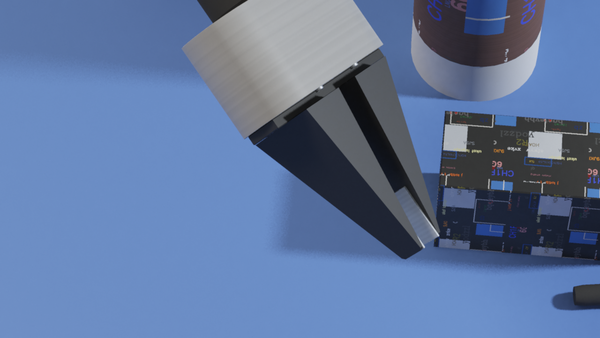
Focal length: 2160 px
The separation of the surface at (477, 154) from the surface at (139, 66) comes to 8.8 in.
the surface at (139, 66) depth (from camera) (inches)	49.5
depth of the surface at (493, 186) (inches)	44.7
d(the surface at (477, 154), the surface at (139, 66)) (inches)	8.8
